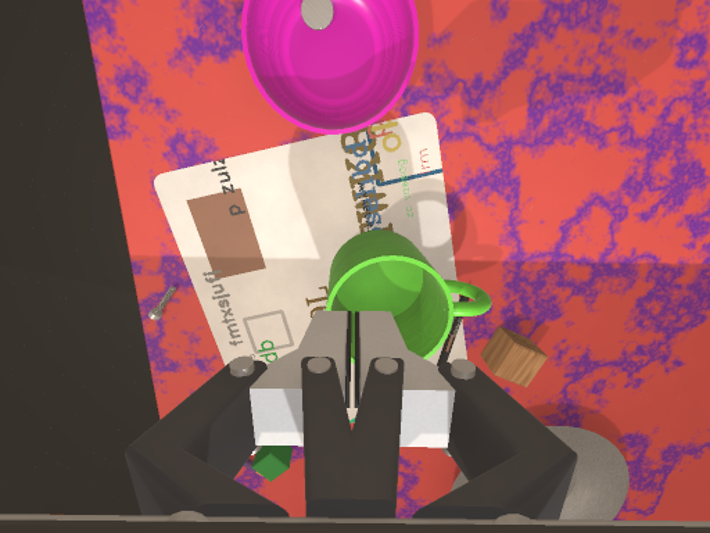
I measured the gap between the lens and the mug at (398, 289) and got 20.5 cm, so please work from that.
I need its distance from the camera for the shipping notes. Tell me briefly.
The depth of the mug at (398, 289) is 20.5 cm.
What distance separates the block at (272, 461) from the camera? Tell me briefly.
Along the camera's viewing axis, the block at (272, 461) is 22.3 cm out.
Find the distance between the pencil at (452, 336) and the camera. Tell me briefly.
The pencil at (452, 336) has a depth from the camera of 21.3 cm.
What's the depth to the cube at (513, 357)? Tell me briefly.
Seen from the camera, the cube at (513, 357) lies at a depth of 19.9 cm.
